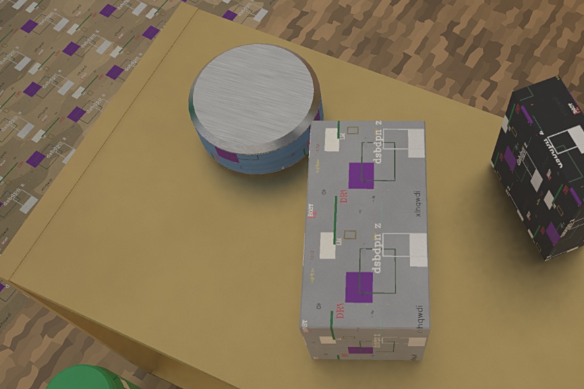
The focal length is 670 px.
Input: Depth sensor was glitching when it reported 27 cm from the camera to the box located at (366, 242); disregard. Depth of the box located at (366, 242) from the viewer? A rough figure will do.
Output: Roughly 35 cm
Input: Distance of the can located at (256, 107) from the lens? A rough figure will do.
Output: Roughly 42 cm
